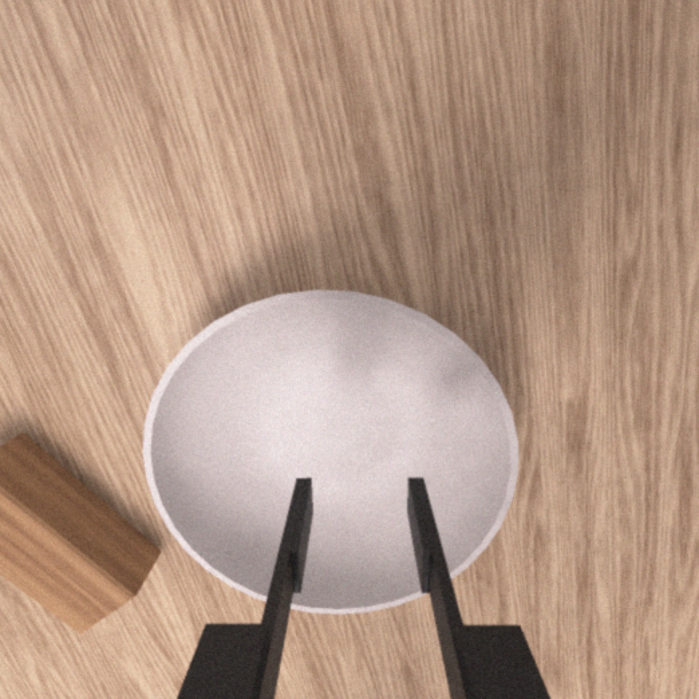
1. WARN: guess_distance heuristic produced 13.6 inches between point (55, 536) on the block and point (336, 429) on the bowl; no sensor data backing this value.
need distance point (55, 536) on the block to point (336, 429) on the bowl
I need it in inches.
5.5 inches.
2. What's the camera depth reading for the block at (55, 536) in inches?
7.7 inches.
